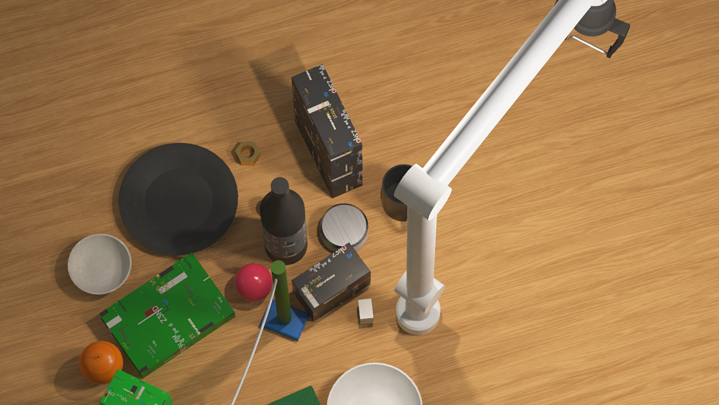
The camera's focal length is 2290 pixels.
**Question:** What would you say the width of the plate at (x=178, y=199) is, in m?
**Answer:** 0.21 meters

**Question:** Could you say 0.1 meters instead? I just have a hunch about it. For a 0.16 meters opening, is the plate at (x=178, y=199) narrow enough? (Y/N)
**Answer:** N

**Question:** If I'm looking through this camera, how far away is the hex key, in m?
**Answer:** 3.82 meters

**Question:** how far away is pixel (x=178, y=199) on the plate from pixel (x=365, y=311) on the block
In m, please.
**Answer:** 0.4 meters

